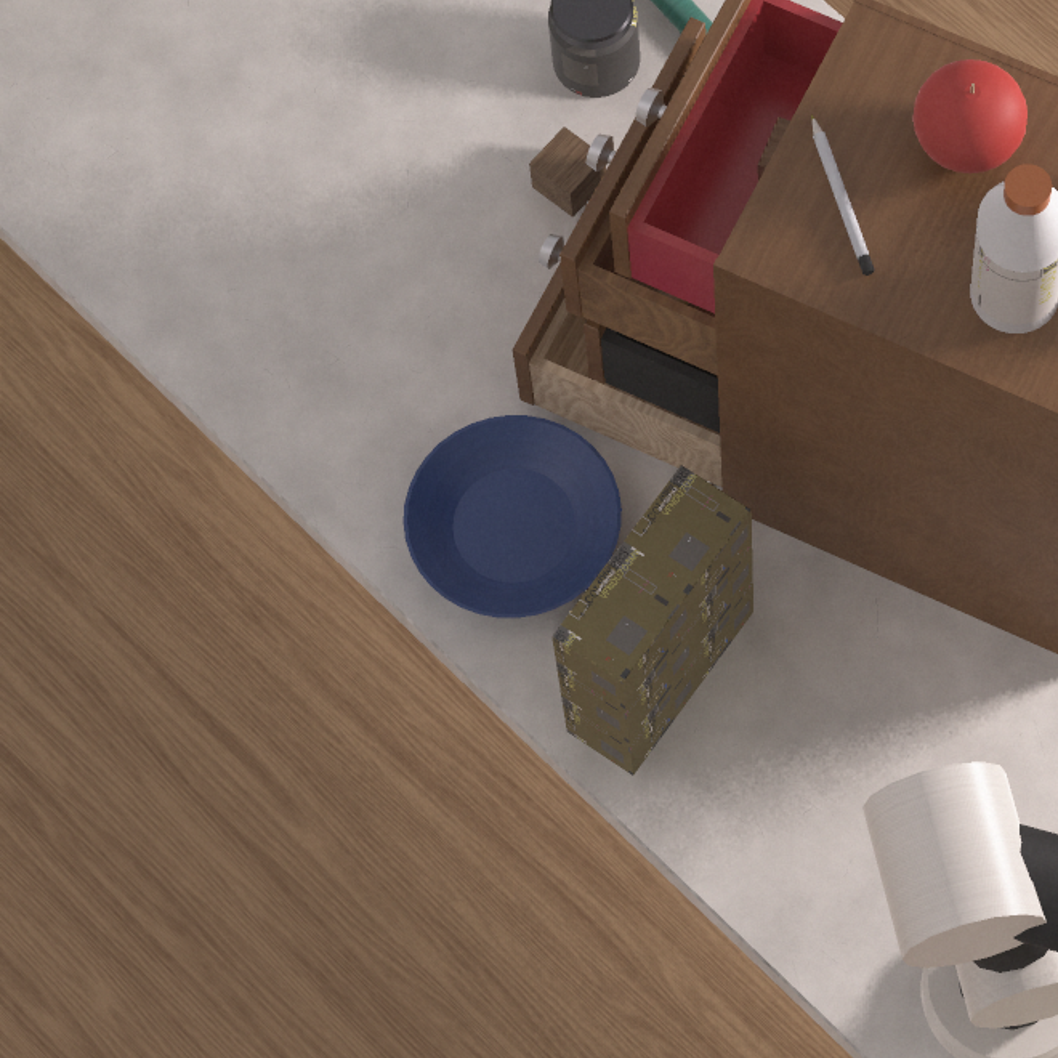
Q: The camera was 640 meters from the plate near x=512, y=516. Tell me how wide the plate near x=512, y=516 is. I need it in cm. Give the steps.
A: 640 meters can't be right, so I'll go by the picture.
Depth: about 306.4 cm
Opposite edges: (404, 516), (621, 516)
Apparent size = 621 - 404 = 217 px
Focal length: about 4040 px
True size = depth * apparent size / focal length = 306.4 * 217 / 4040 = 16.5 cm
